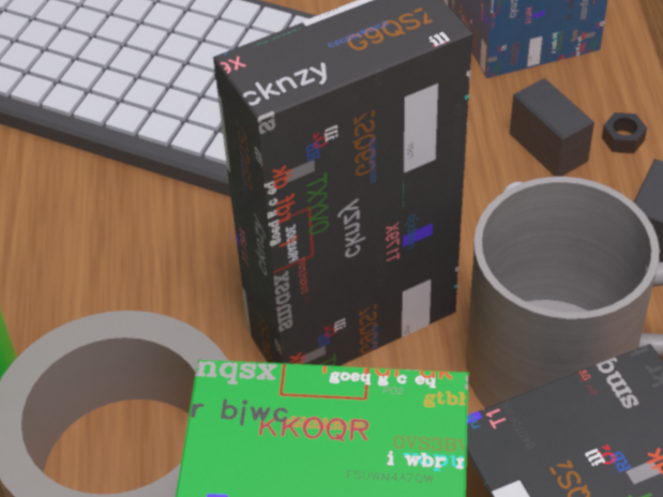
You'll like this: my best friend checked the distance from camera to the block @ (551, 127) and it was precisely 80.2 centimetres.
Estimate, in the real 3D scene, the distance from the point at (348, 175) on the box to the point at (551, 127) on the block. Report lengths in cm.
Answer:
~20.3 centimetres
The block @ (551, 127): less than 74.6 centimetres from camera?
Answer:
no
